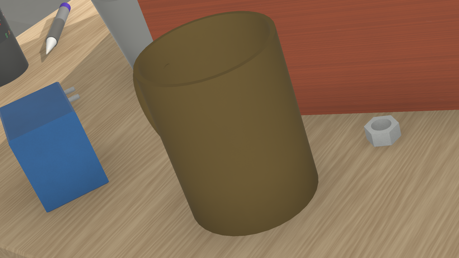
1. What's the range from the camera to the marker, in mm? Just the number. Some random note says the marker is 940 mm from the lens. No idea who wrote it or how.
782
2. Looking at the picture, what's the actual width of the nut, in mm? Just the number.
22
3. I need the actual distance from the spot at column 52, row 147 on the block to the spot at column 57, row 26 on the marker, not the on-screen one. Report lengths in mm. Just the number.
336
